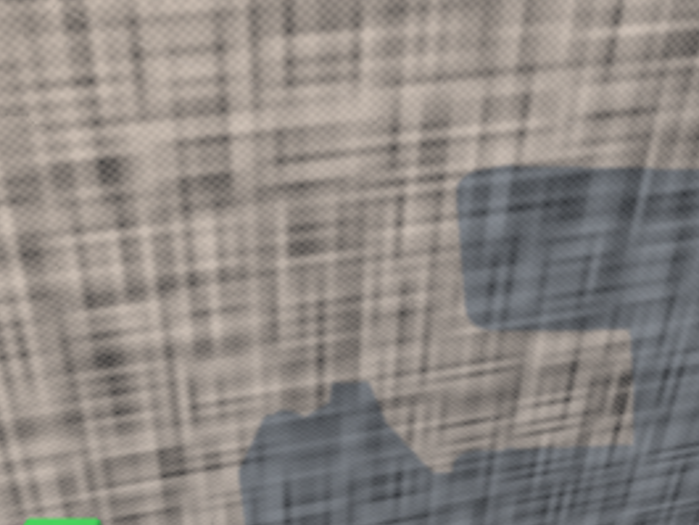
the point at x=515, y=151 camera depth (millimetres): 256
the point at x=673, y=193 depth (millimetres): 277
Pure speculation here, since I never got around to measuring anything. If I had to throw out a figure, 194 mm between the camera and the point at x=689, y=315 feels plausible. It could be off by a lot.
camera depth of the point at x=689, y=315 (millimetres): 307
